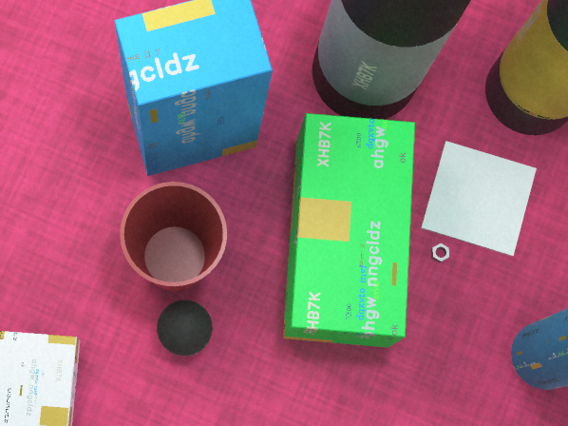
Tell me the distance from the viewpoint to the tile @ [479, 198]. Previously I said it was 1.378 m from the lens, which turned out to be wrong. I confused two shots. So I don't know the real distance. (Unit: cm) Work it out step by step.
Physical span ≈ 7.6 cm
Endpoints: (433, 184), (525, 212)
Span in the image = √((525 - 433)² + (212 - 184)²) = 96 px
Focal length ≈ 1050 px
Depth = focal length · physical span / span in the image = 1050 · 7.6 / 96 = 83.1 cm
